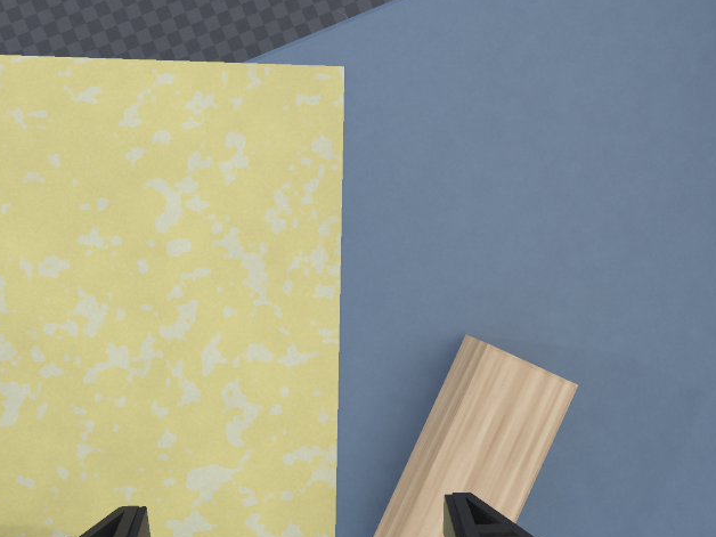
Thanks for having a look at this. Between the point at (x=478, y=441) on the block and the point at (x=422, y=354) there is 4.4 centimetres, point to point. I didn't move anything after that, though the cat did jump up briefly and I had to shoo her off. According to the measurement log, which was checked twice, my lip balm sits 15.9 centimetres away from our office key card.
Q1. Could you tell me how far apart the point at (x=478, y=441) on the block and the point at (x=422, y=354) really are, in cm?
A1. 4.4 centimetres

